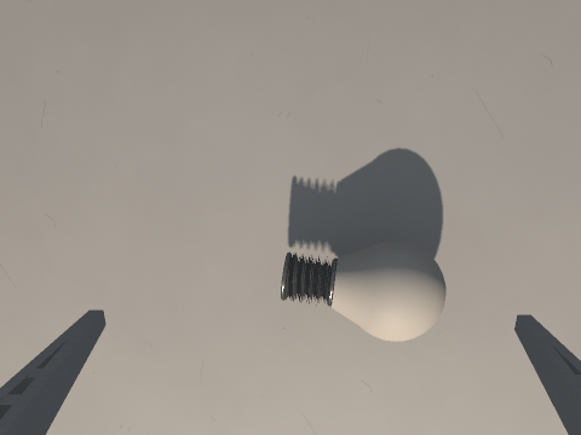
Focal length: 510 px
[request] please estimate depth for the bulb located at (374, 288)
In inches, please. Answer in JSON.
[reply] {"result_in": 9.3}
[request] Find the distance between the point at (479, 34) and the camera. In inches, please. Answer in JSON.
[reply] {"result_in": 10.5}
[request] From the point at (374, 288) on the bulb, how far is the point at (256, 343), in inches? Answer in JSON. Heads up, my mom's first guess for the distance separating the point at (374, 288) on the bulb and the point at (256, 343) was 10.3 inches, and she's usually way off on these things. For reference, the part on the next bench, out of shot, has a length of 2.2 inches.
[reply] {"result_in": 3.6}
